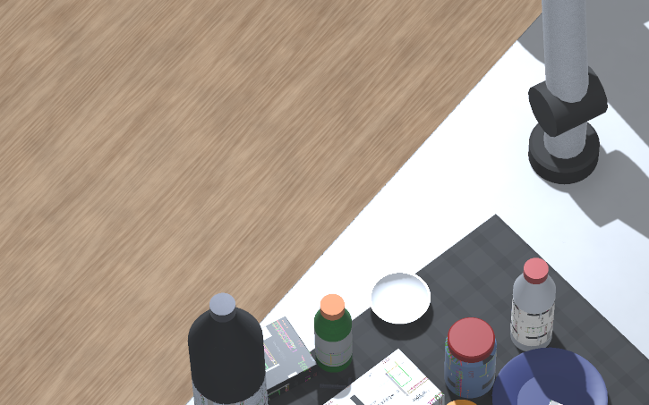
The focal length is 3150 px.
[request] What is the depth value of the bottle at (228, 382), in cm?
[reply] 368
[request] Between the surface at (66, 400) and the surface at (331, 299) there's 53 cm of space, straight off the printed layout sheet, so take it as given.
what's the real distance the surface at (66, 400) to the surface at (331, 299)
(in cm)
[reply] 53
